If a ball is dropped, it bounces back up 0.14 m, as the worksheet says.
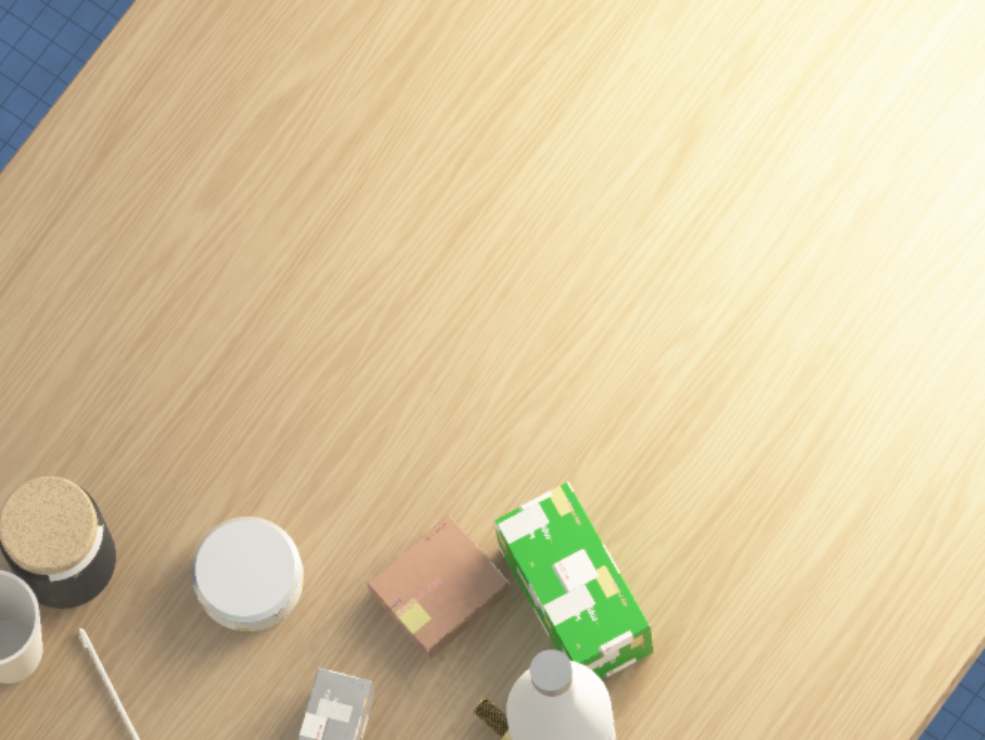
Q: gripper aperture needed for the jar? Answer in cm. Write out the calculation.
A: Depth ≈ 392.4 cm
Opposite edges: (10, 565), (103, 518)
Apparent size = sqrt((103 - 10)^2 + (565 - 518)^2) = 104 px
Focal length ≈ 5160 px
Actual size = depth * apparent size / focal length = 392.4 * 104 / 5160 = 7.9 cm
